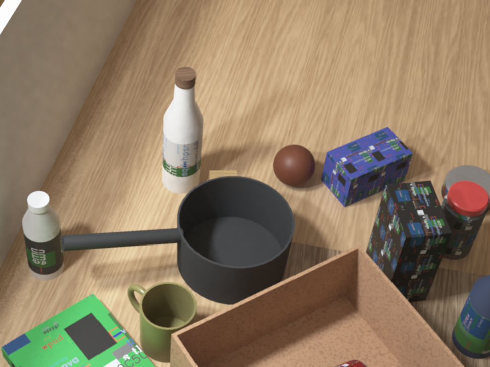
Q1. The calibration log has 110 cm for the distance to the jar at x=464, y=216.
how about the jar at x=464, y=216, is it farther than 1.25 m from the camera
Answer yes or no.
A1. no

